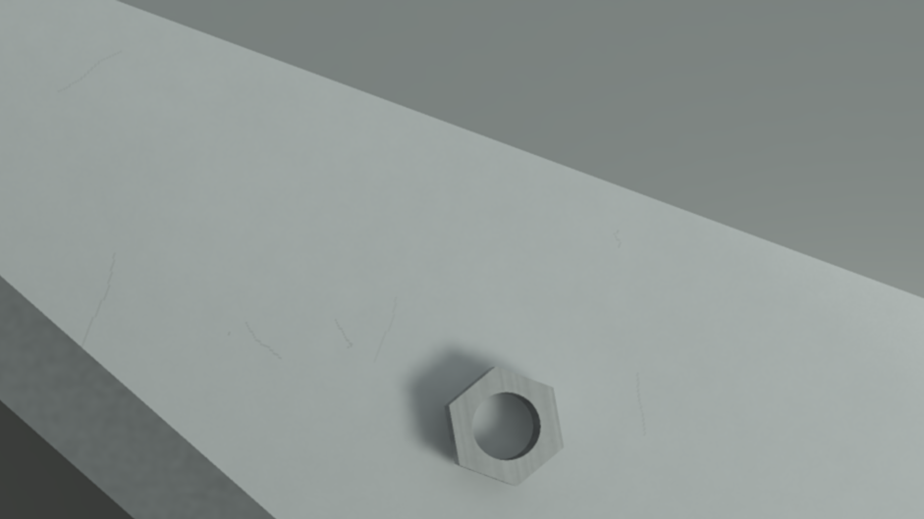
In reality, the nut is 2 centimetres wide.
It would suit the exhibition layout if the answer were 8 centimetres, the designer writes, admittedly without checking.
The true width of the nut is 2 centimetres.
